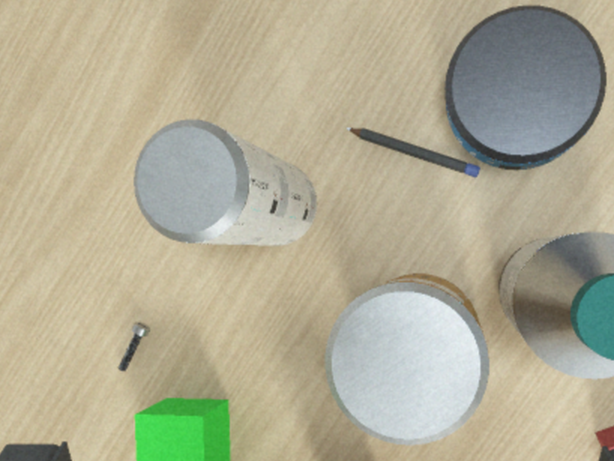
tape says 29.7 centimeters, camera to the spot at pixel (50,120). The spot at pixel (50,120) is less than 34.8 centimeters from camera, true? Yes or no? Yes
